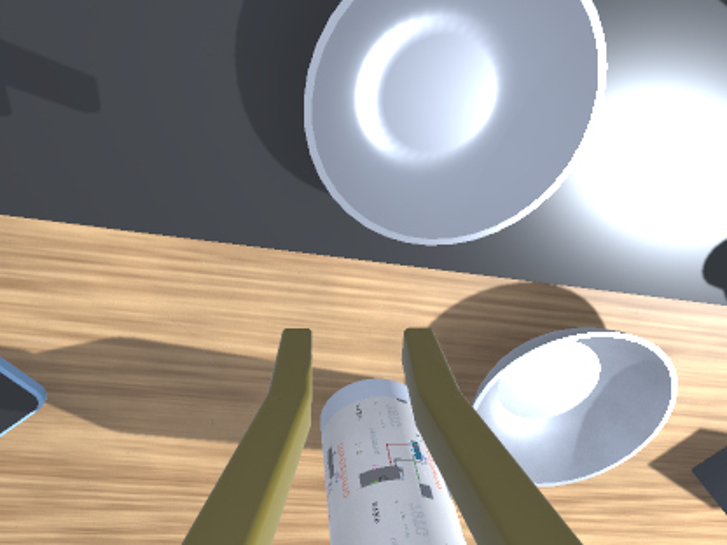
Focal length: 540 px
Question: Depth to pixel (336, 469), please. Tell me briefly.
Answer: The scene depth at pixel (336, 469) is 26.9 cm.

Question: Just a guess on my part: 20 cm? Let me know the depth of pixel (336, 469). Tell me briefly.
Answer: Pixel (336, 469) has a depth from the camera of 26.9 cm.

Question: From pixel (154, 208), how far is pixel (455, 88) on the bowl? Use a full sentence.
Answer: The 3D distance between pixel (455, 88) on the bowl and pixel (154, 208) comes to 14.2 cm.

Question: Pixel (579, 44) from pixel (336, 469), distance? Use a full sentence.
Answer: Taking depth into account, pixel (579, 44) and pixel (336, 469) are 21.6 cm apart.

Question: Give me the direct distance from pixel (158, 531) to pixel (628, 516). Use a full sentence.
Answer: Taking depth into account, pixel (158, 531) and pixel (628, 516) are 33.9 cm apart.

